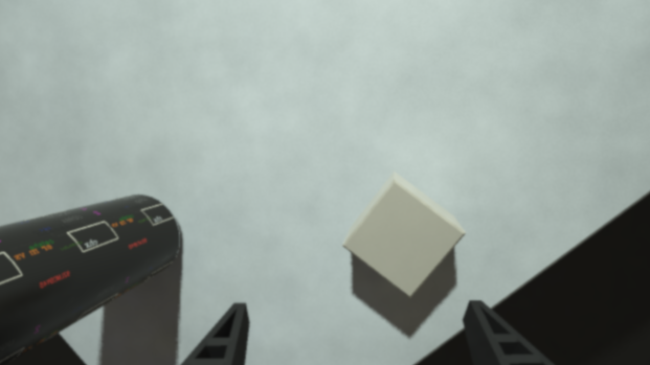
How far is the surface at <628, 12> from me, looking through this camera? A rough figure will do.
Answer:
about 20 centimeters
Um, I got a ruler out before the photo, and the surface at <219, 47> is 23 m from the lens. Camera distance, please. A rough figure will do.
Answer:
That 23 m doesn't fit this picture. I'd estimate 23 centimeters.
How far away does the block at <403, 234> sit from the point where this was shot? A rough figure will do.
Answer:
about 19 centimeters
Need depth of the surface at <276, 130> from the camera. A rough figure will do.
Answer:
about 23 centimeters
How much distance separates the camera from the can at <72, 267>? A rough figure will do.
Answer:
about 17 centimeters
